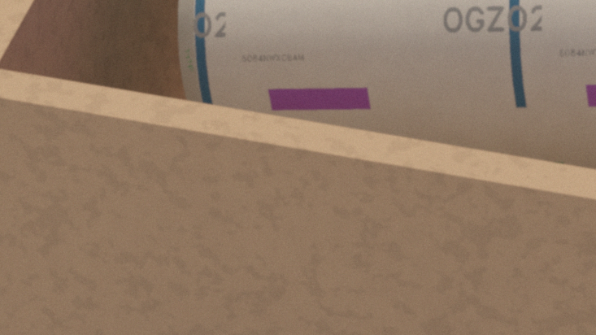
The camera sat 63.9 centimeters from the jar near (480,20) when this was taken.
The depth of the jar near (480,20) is 63.9 centimeters.
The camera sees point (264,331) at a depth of 62.9 centimeters.
